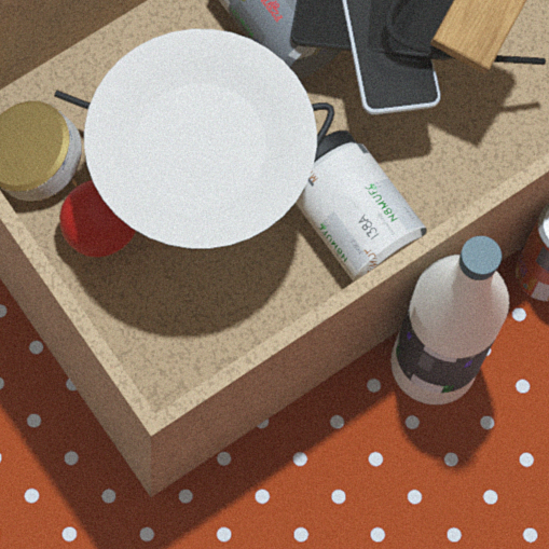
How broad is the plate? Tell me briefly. The width of the plate is 0.6 feet.
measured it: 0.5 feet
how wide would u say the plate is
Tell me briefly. The width across the plate works out to 0.5 feet.
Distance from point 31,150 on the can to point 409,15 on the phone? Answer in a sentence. The Euclidean distance from point 409,15 on the phone to point 31,150 on the can measures 0.9 feet.
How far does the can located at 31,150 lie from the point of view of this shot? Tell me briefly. The depth of the can located at 31,150 is 5.1 feet.
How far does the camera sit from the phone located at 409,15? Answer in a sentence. The phone located at 409,15 is at a depth of 5.1 feet.
